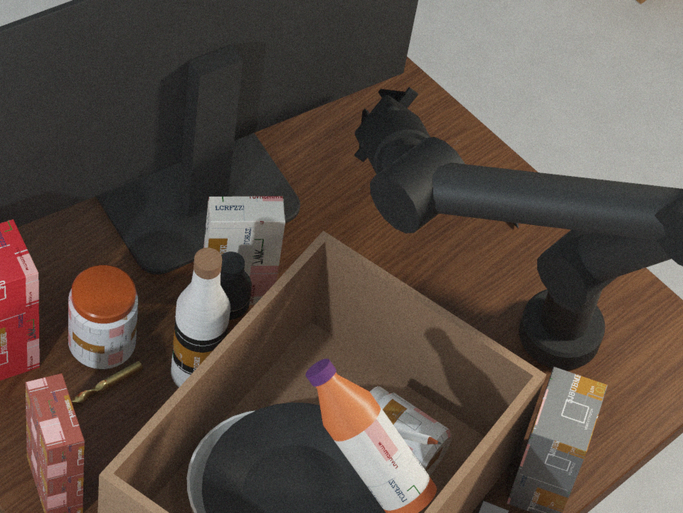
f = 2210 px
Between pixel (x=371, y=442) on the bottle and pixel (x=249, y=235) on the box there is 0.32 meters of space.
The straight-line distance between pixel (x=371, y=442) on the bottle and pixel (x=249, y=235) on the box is 0.32 meters.
